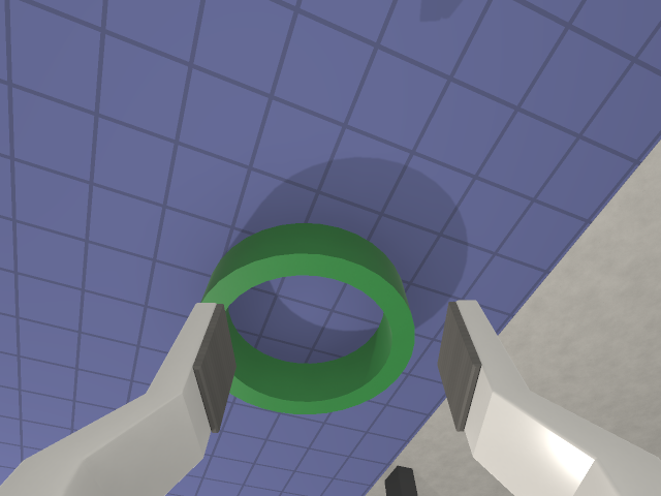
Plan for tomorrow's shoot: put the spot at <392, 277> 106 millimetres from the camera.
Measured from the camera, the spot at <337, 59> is 134 millimetres away.
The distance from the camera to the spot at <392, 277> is 164 millimetres.
